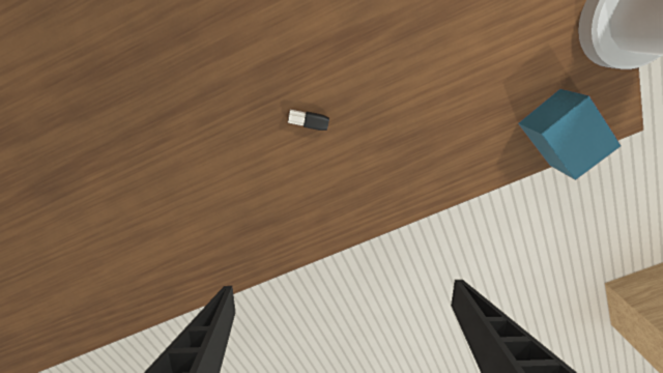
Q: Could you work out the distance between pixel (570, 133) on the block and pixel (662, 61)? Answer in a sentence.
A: The straight-line distance between pixel (570, 133) on the block and pixel (662, 61) is 1.409 m.
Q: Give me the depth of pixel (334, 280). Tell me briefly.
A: The camera is separated from pixel (334, 280) by 1.597 m.
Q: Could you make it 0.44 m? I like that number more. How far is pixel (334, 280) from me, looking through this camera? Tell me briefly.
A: The z-distance from the camera to pixel (334, 280) is 1.597 m.
